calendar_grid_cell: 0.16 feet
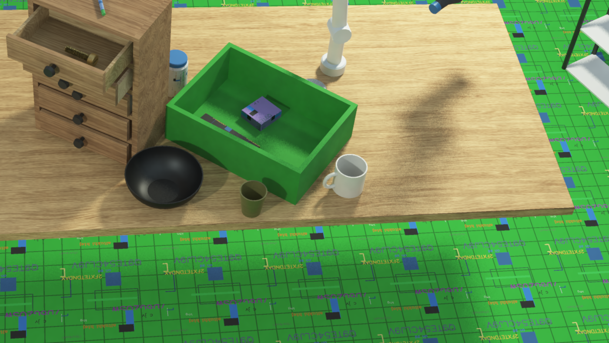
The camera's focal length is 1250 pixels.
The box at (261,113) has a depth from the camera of 11 feet.
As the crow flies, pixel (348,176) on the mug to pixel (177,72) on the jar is 2 feet.
